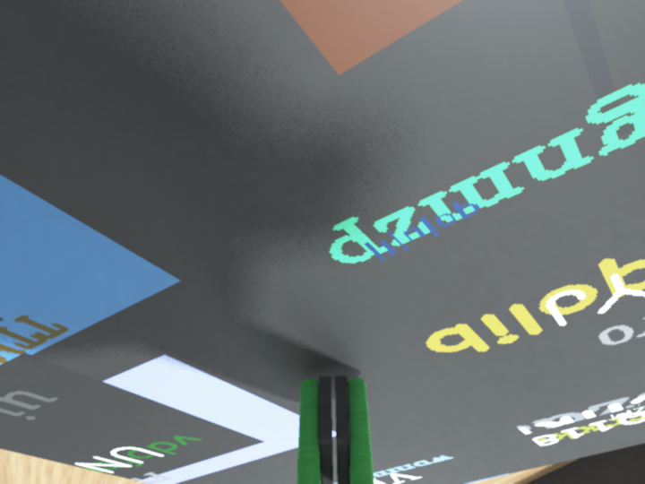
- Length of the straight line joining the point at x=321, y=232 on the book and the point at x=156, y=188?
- 21 millimetres
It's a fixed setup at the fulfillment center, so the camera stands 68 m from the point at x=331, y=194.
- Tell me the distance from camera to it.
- I think there's been a mix-up: it looks like 68 millimetres, not 68 m.
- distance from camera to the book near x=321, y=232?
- 73 millimetres
